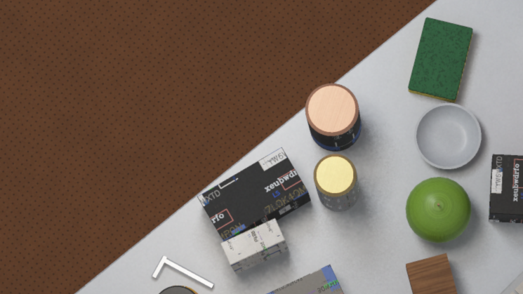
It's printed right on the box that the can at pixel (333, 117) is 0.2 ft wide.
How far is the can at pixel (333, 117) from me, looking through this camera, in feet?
10.1
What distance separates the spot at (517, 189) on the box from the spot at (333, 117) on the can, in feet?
0.8
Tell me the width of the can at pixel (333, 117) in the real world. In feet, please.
0.2
